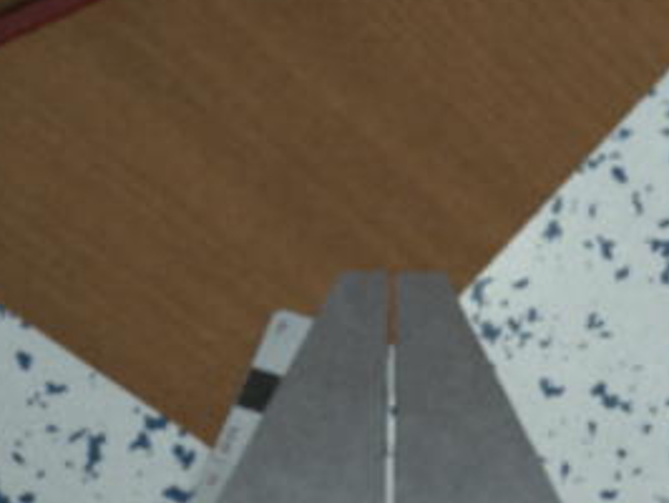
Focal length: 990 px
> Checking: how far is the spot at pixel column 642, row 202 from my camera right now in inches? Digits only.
14.1
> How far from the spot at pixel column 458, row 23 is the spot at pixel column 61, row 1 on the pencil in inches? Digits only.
5
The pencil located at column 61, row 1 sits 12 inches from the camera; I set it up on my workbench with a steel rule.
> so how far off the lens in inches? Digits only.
12
